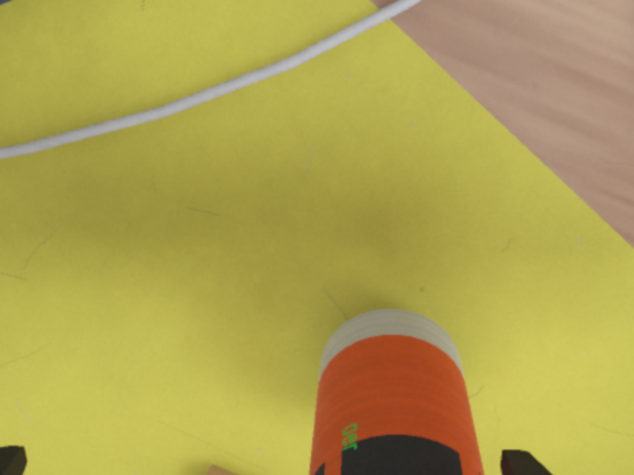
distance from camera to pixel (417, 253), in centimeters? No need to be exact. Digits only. 21
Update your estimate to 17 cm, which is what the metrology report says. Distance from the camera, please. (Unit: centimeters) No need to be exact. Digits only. 17
